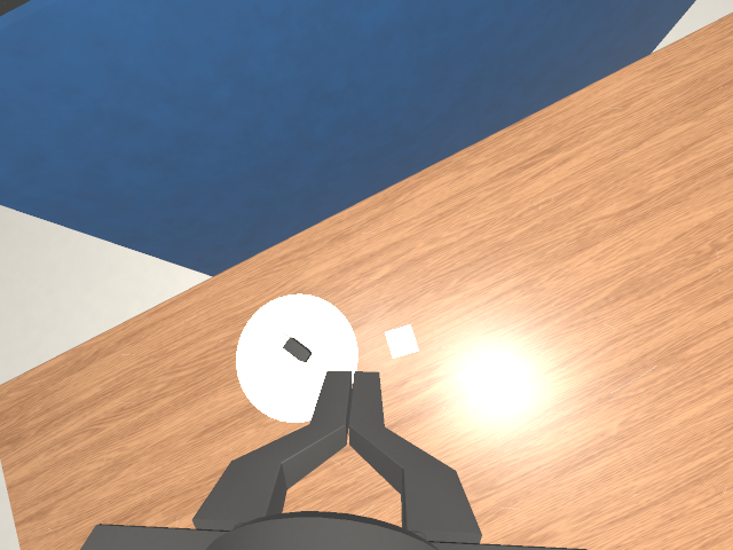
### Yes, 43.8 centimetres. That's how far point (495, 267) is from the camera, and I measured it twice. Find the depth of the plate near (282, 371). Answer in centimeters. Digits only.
43.9

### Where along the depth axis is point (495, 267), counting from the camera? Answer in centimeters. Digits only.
43.8

